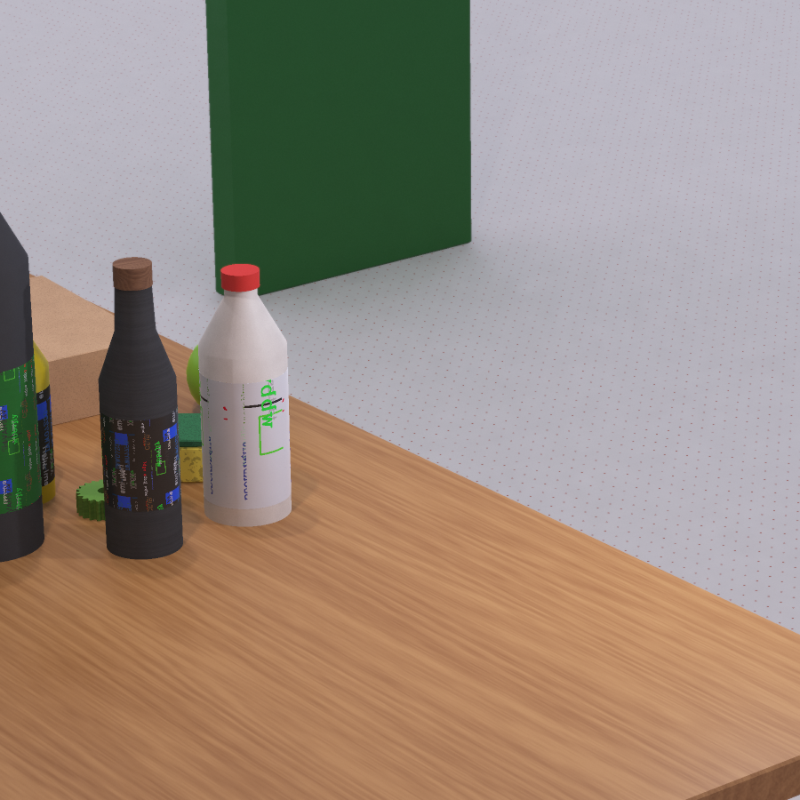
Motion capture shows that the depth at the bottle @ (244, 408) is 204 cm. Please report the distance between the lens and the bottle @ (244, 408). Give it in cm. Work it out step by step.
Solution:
Distance = 204.0 cm (as stated)
Answer: 204.0 cm
